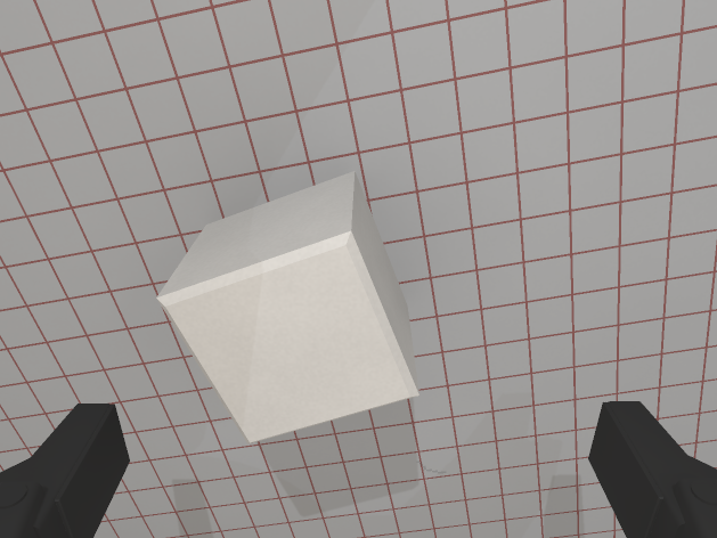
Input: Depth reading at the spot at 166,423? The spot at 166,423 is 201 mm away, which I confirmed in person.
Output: The depth is 201 mm.
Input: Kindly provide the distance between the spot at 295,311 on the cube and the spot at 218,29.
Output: Straight line: 76 mm.
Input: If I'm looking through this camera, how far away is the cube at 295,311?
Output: That's 123 mm.
